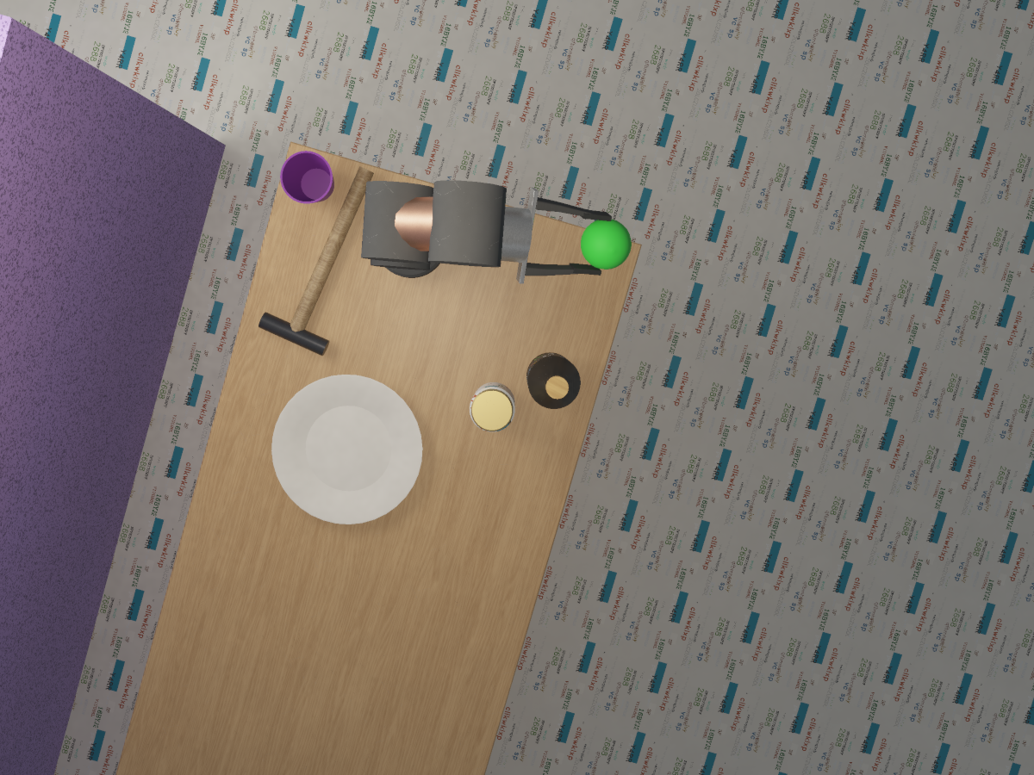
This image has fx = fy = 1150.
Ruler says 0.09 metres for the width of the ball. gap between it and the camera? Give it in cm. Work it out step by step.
Actual span ≈ 9.0 cm, as given
Edges: (581, 244), (631, 244)
Span in the image = 631 - 581 = 50 px
Depth = focal length * actual span / span in the image = 1150 * 9.0 / 50 = 207.0 cm
